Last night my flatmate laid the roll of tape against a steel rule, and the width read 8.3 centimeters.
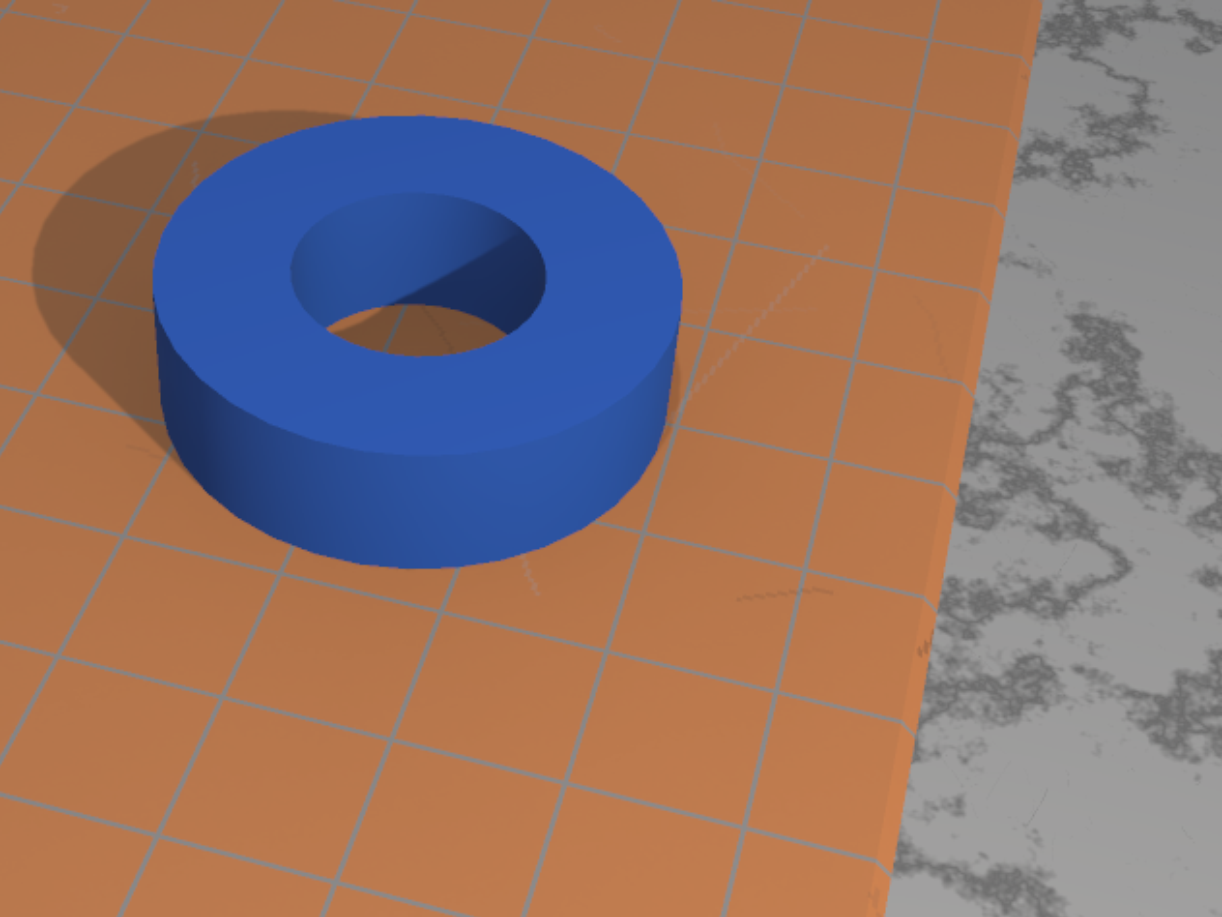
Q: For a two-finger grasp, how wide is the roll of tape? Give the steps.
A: Real size ≈ 8.3 cm, as given
Answer: 8.3 cm
